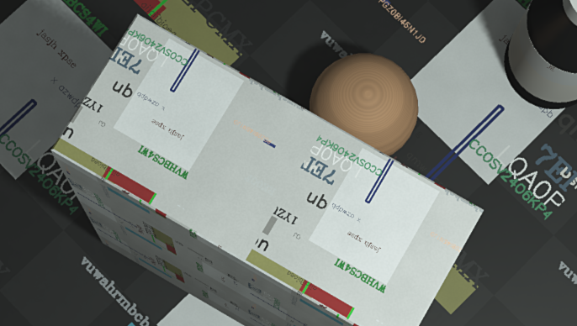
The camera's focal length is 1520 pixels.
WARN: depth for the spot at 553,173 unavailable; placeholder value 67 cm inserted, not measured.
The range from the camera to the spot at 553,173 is 81.4 cm.
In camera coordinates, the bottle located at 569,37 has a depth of 73.2 cm.
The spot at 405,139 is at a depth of 78.3 cm.
